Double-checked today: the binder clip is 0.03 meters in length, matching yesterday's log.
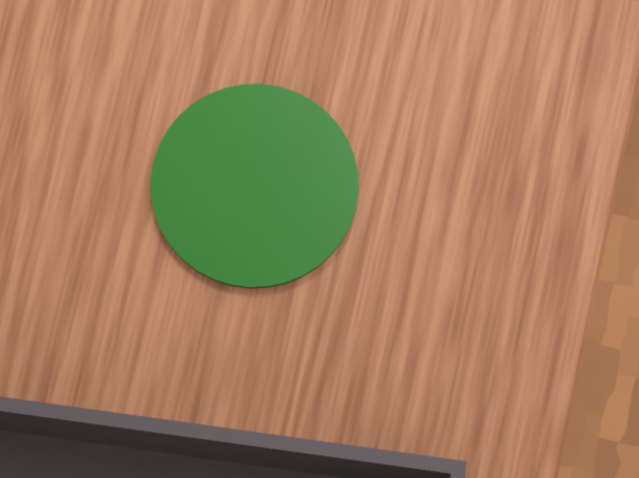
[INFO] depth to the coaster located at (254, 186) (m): 1.25
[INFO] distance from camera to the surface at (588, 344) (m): 2
